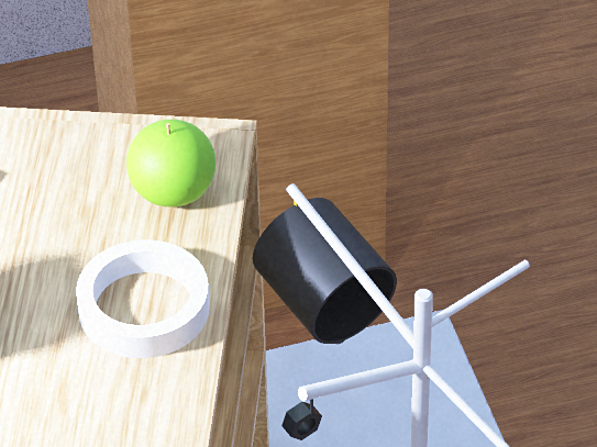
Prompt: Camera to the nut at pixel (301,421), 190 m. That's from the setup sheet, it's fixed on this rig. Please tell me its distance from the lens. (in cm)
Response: 190 m can't be right. It looks like about 186cm.

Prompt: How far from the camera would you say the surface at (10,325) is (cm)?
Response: 187cm.

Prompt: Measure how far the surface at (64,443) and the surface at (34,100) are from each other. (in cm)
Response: I'd say 213cm.

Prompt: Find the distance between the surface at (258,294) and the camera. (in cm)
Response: 217cm or so.

